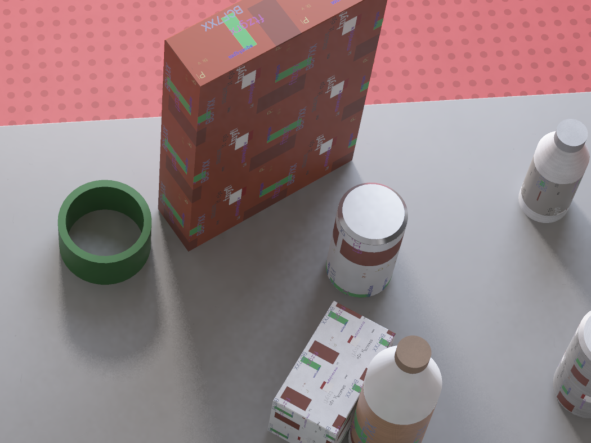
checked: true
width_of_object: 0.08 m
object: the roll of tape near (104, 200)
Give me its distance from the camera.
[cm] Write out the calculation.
Actual size ~ 8.0 cm (given)
Edges: (58, 232), (151, 232)
Size in pixels = 151 - 58 = 93 px
Focal length ~ 1900 px
Distance = focal length * actual size / size in pixels = 1900 * 8.0 / 93 = 163.4 cm
